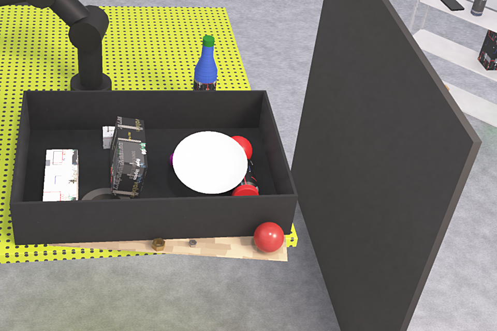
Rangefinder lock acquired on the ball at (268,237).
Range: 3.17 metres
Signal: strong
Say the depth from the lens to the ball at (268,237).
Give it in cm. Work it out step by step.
Distance = 317.0 cm, as given
No estimate is needed, so the answer is 317.0 cm.
